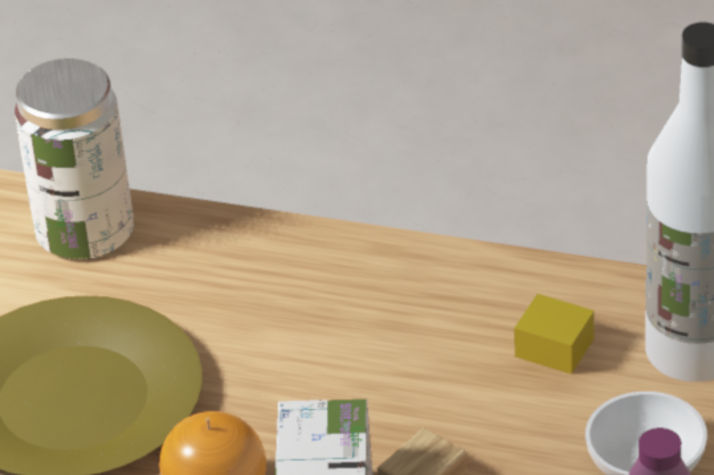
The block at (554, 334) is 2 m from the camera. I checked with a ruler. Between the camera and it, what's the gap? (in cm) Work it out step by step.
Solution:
Depth ≈ 200.0 cm (your figure)
Answer: 200.0 cm
